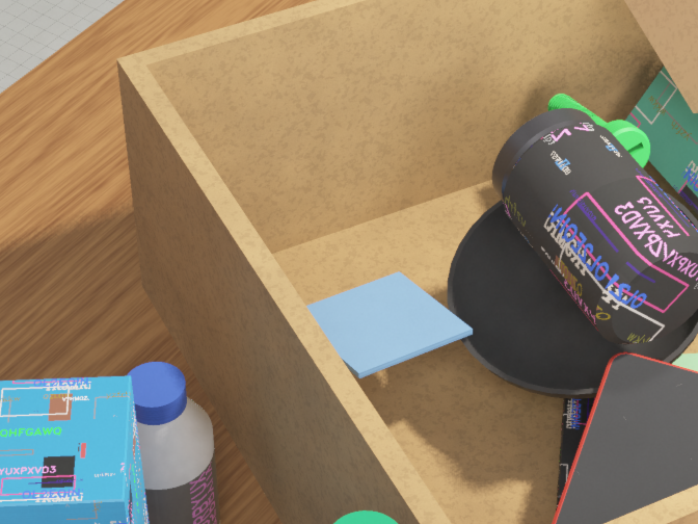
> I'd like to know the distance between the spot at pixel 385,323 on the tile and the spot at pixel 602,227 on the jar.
5.4 inches.
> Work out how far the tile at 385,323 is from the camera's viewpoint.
43.2 inches.
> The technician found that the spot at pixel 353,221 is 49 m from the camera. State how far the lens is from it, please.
That 49 m doesn't fit this picture. I'd estimate 48.8 inches.
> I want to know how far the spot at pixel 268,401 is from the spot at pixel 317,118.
8.3 inches.
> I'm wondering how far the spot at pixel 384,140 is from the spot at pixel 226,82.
4.9 inches.
